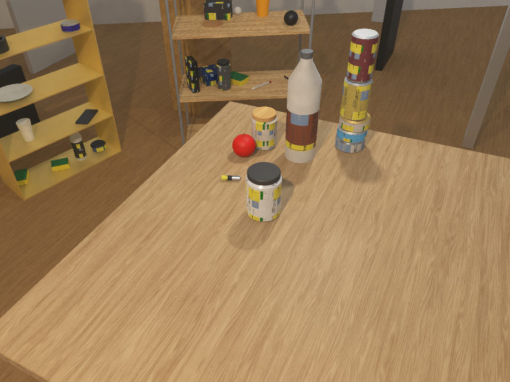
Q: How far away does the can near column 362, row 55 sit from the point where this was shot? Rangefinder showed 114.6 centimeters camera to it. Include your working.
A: Distance = 114.6 cm (from the question)
There's nothing to calculate: the depth is 114.6 cm.
